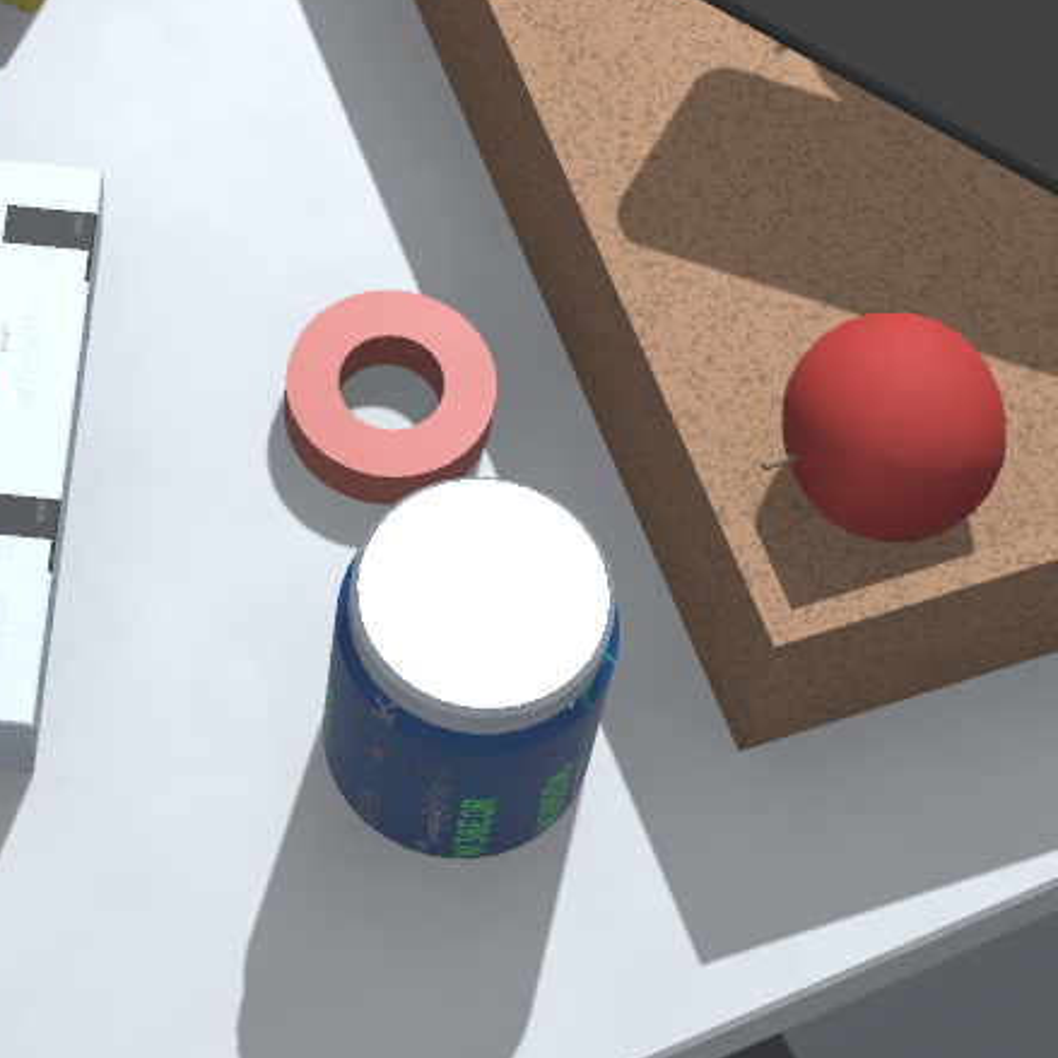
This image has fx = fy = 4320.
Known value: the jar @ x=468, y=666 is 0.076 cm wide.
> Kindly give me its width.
I think there's been a mix-up: it looks like 0.076 metres, not 0.076 cm.
